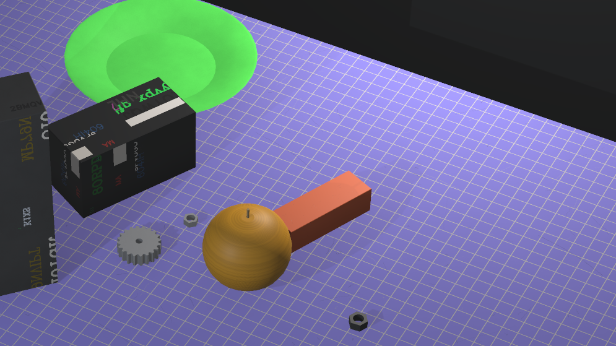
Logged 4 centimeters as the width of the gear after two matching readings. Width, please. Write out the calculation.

Actual size ≈ 4.0 cm, as given
So the width is 4.0 cm.
